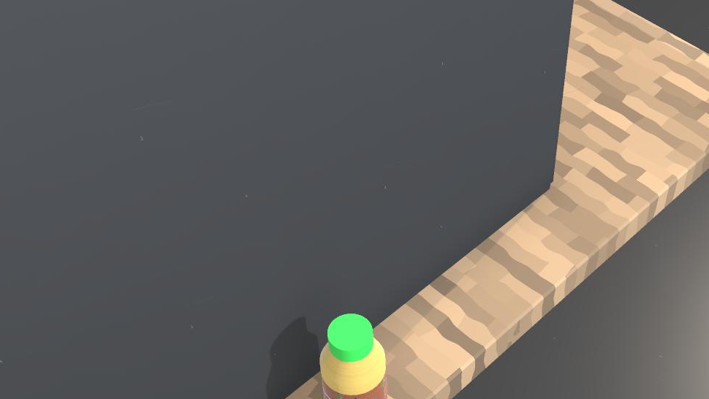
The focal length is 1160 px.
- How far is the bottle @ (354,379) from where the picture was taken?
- 770 millimetres.
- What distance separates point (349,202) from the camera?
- 768 millimetres.
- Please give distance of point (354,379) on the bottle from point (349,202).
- 118 millimetres.
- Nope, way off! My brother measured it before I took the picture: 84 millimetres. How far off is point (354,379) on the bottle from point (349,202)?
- 84 millimetres.
